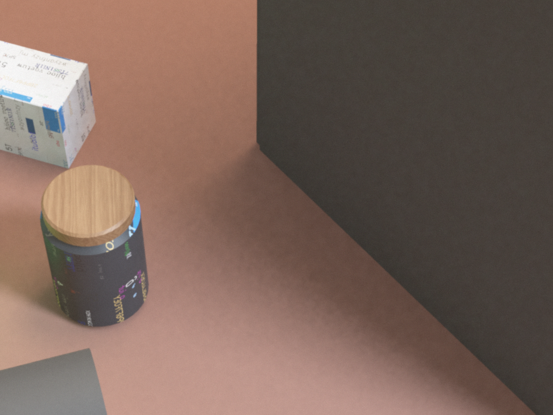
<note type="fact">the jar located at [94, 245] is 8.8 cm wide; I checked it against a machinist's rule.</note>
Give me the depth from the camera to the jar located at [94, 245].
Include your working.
Actual span ≈ 8.8 cm (your figure)
Edge pixels: (47, 252), (143, 238)
Span in the image = √((143 - 47)² + (252 - 238)²) = 97 px
Focal length ≈ 1270 px
Distance from the camera = focal length × actual span / span in the image = 1270 × 8.8 / 97 = 115.2 cm
